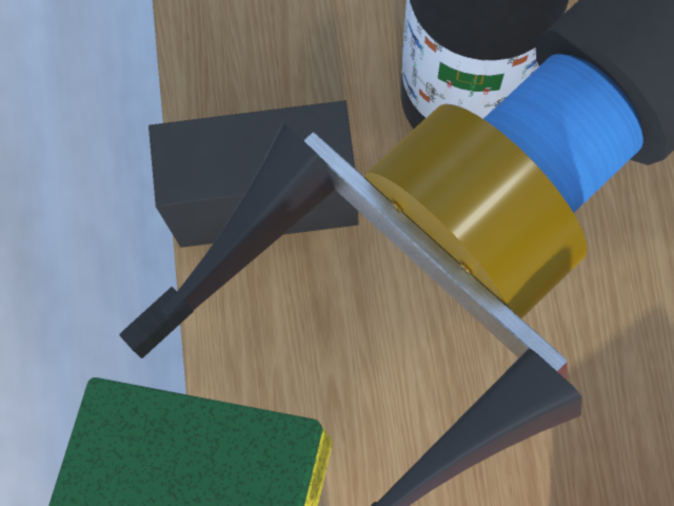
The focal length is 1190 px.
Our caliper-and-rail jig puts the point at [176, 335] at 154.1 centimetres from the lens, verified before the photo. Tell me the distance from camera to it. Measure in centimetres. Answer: 154.1 centimetres
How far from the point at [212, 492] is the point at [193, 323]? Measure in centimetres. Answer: 43.1 centimetres
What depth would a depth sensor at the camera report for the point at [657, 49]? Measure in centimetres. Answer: 46.3 centimetres
